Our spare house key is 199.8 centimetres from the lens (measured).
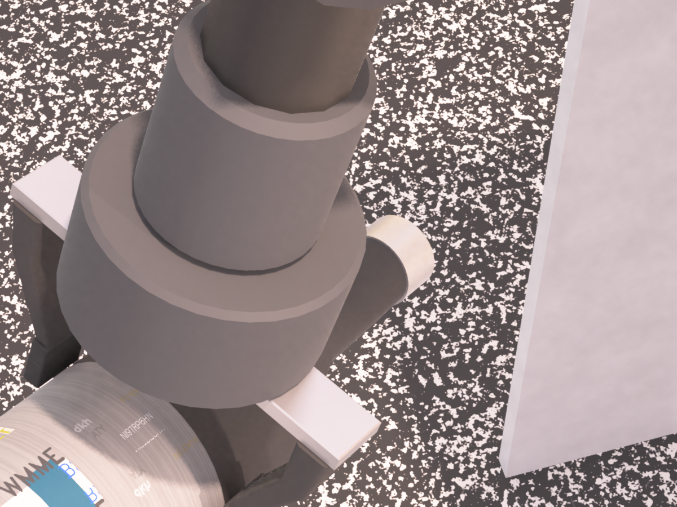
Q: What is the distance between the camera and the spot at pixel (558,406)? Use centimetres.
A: 157.3 centimetres.
